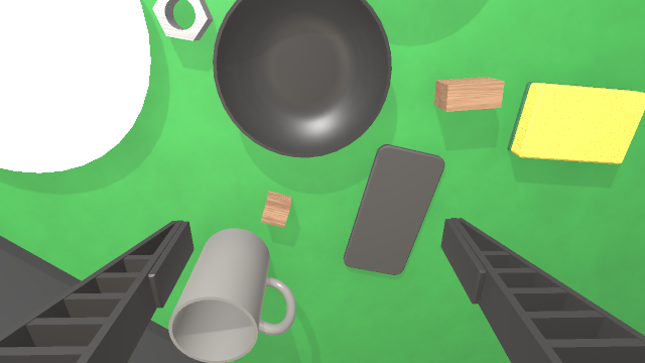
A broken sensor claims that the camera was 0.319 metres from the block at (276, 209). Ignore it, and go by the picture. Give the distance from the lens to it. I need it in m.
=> 0.364 metres
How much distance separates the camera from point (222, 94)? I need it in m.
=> 0.308 metres
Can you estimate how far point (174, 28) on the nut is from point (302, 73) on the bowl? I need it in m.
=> 0.114 metres
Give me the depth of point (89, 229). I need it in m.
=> 0.392 metres
